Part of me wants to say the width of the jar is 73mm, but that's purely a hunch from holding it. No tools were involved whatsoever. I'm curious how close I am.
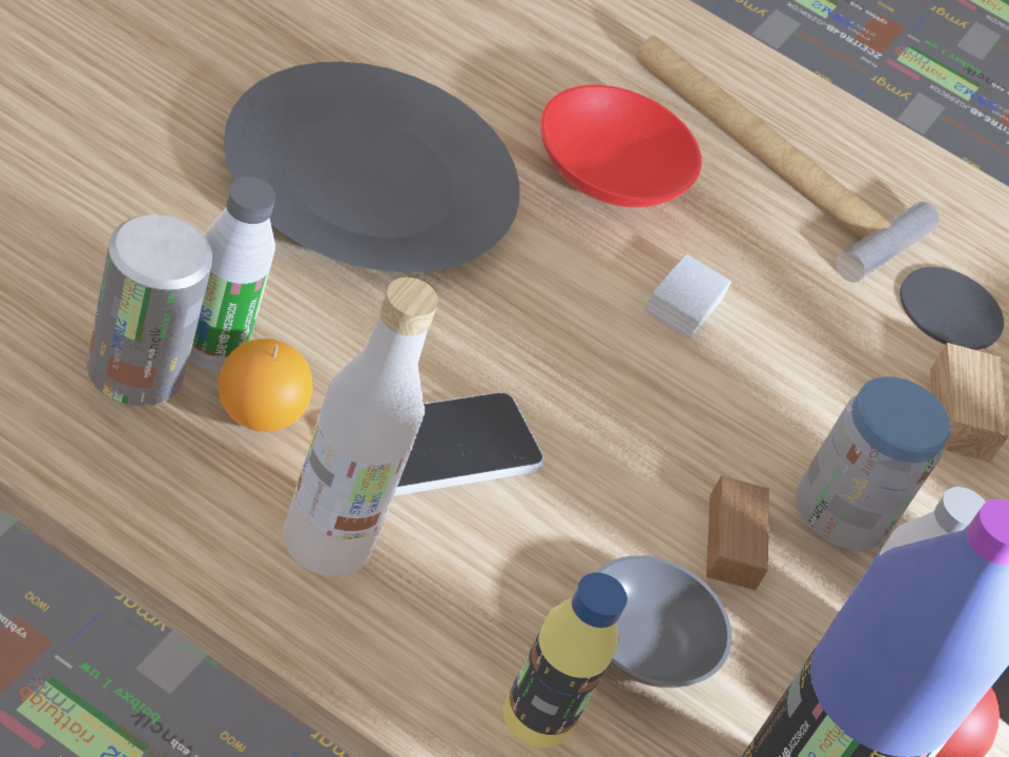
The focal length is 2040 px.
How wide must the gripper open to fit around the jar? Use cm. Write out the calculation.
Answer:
Depth ≈ 138.4 cm
Edges: (829, 433), (916, 492)
Span in pixels = √((916 - 829)² + (492 - 433)²) = 105 px
Real span = depth · span in pixels / focal length = 138.4 · 105 / 2040 = 7.1 cm
